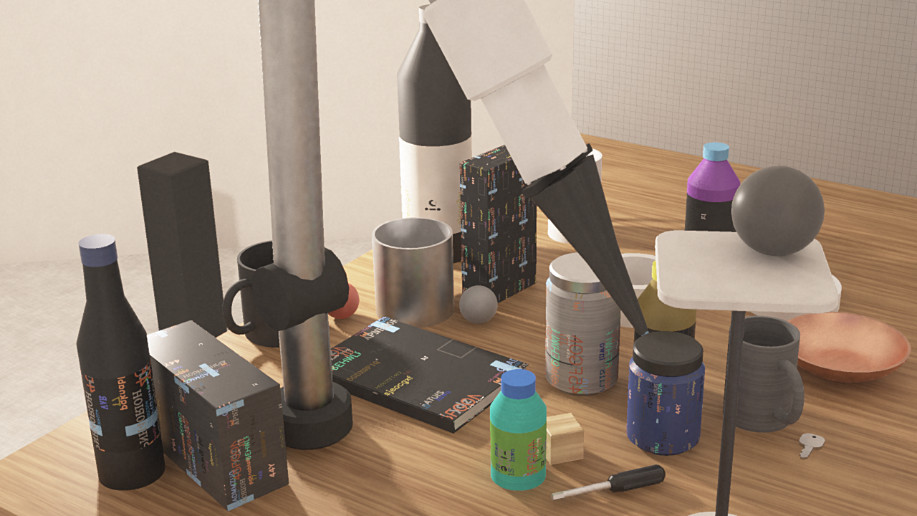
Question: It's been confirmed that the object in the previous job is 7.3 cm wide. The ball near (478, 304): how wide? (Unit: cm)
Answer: 4.2

